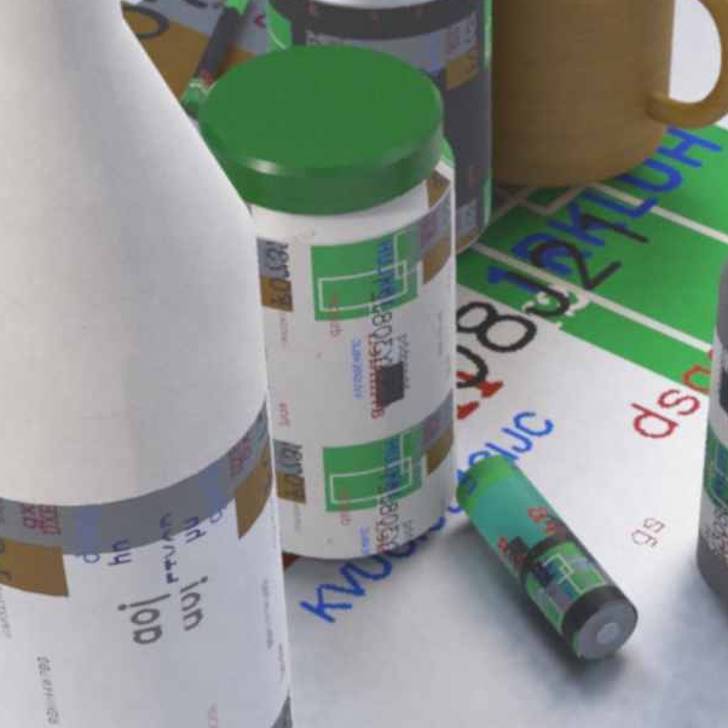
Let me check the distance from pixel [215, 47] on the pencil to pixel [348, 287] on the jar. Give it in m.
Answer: 0.306 meters
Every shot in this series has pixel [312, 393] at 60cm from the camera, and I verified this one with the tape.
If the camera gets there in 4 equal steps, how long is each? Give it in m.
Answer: 0.15 meters
